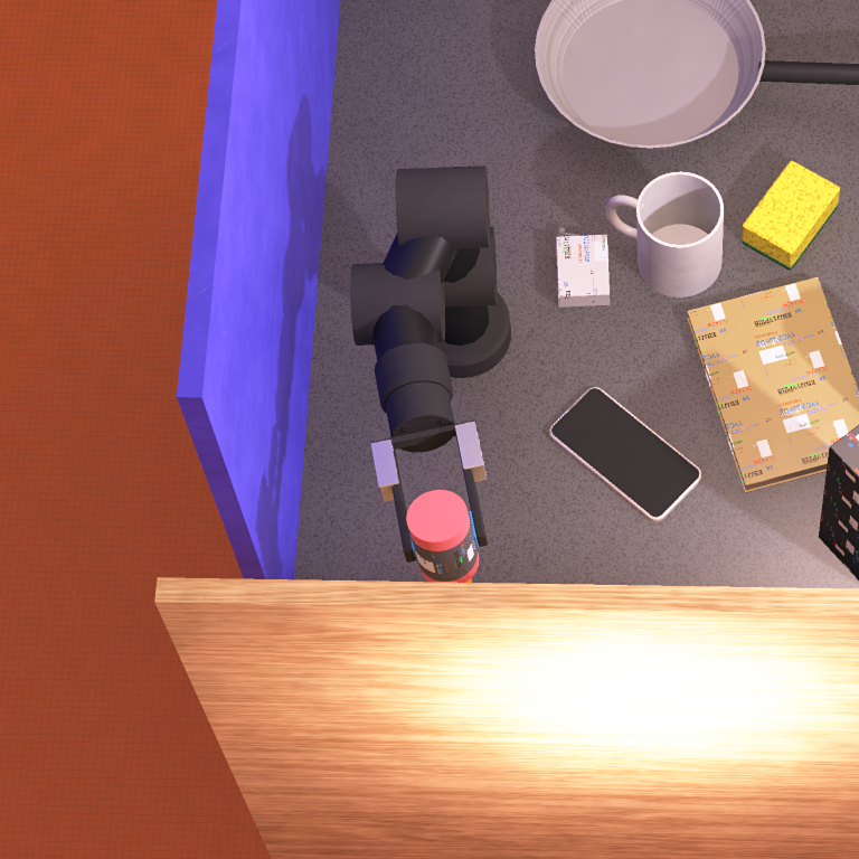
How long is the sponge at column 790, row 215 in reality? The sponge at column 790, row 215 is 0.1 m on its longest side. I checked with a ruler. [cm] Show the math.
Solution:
Real size ≈ 10.0 cm (your figure)
No estimate is needed, so the answer is 10.0 cm.
